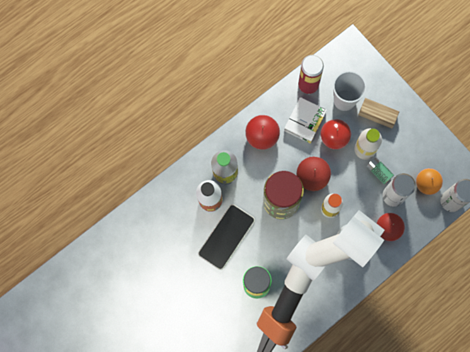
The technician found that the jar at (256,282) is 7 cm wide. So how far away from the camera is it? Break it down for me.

Real size = 7.0 cm (from the question)
Opposite edges: (242, 282), (271, 282)
Size in pixels = 271 - 242 = 29 px
Focal length ≈ 760 px
Depth = focal length × real size / size in pixels = 760 × 7.0 / 29 = 183.4 cm
